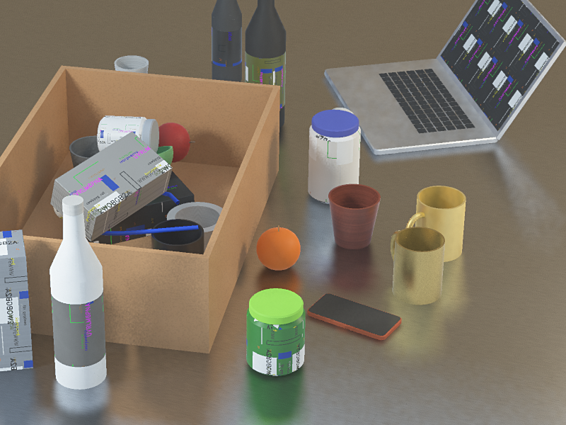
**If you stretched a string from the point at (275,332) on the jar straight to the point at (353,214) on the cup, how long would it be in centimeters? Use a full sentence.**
Going straight from the point at (275,332) on the jar to the point at (353,214) on the cup covers 39 cm.

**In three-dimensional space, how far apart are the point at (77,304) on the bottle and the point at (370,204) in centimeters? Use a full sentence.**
The vector from the point at (77,304) on the bottle to the point at (370,204) has a length of 65 cm.

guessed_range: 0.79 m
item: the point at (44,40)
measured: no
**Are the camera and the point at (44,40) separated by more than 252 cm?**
yep

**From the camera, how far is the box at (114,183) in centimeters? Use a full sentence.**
Along the camera's viewing axis, the box at (114,183) is 287 cm out.

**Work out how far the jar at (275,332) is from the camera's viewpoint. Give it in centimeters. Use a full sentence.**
Along the camera's viewing axis, the jar at (275,332) is 270 cm out.

